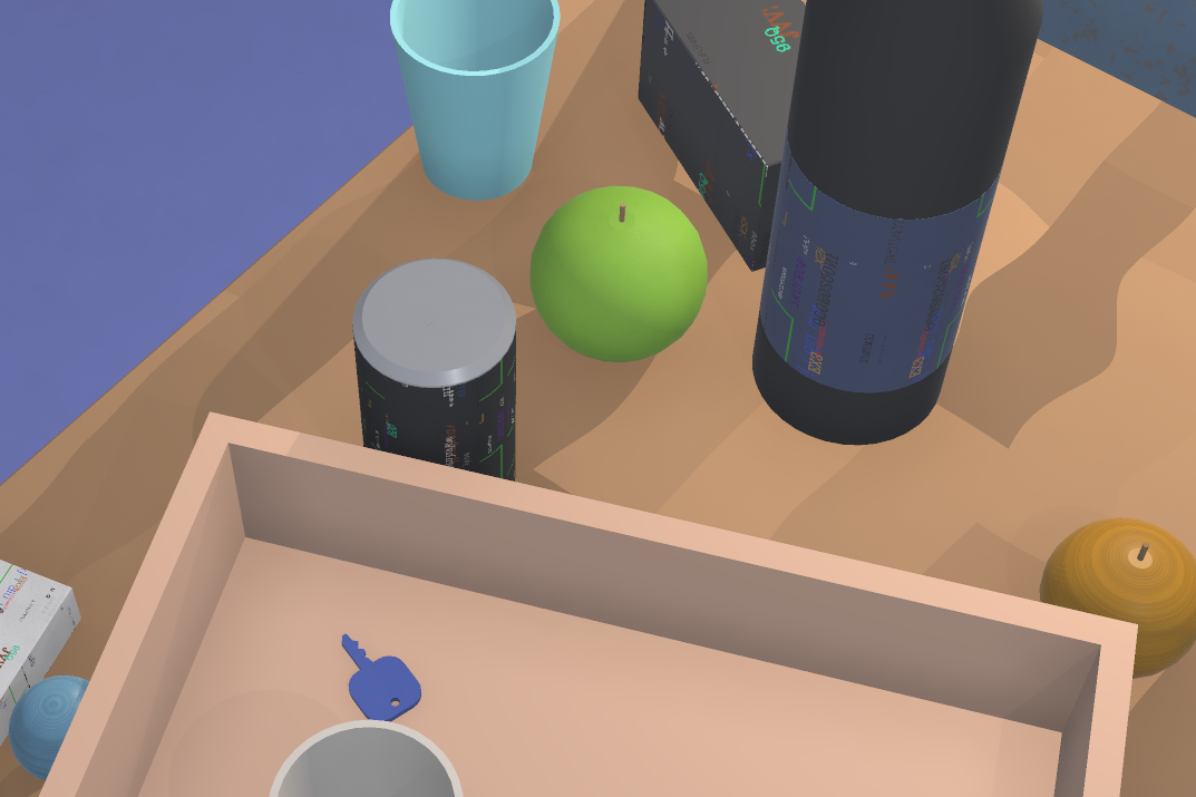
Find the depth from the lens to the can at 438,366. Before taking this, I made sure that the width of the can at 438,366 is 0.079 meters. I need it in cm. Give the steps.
Real size = 7.9 cm (from the question)
Edges: (357, 370), (515, 370)
Apparent size = 515 − 357 = 158 px
Focal length ≈ 2120 px
Distance from the camera = focal length × real size / apparent size = 2120 × 7.9 / 158 = 106.0 cm
